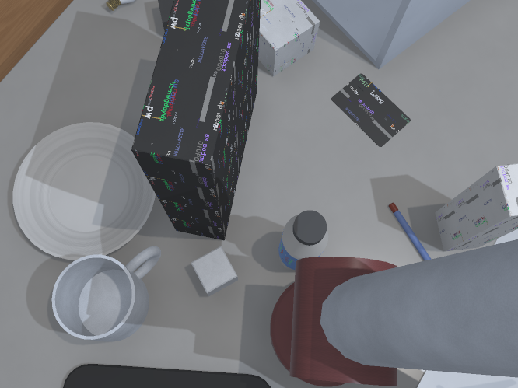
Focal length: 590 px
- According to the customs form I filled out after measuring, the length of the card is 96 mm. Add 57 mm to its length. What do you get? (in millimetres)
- 153 mm
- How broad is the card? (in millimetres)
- 58 mm
